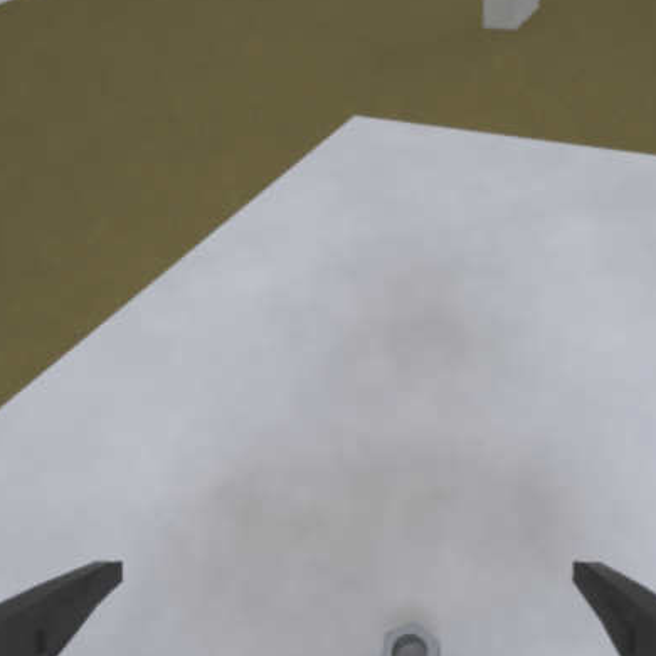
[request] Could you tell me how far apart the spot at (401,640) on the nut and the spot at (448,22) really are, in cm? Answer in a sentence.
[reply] I get 287.3 cm.
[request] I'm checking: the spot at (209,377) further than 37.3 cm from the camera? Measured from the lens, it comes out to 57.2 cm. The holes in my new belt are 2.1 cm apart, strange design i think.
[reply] Yep
